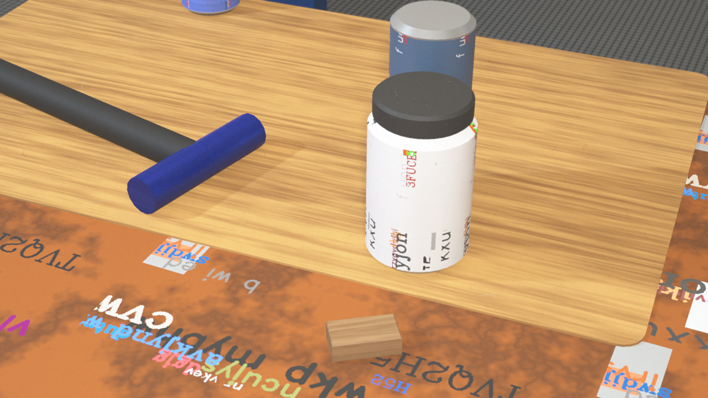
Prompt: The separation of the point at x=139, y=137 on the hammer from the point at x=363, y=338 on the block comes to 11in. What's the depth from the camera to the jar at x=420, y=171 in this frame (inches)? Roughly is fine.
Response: 27

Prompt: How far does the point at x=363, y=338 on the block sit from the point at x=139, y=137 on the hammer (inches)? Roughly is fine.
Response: 11

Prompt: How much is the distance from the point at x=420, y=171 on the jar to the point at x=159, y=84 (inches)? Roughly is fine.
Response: 14

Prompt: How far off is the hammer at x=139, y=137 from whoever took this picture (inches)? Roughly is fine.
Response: 33

